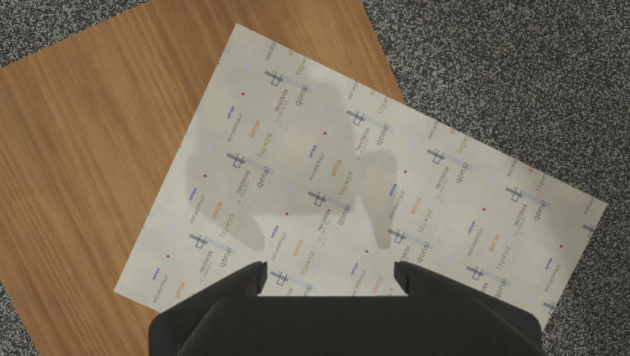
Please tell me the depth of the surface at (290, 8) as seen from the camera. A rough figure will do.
around 17 cm
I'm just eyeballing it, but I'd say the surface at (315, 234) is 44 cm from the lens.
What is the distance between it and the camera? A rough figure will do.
around 18 cm
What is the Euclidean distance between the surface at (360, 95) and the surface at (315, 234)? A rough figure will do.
around 10 cm
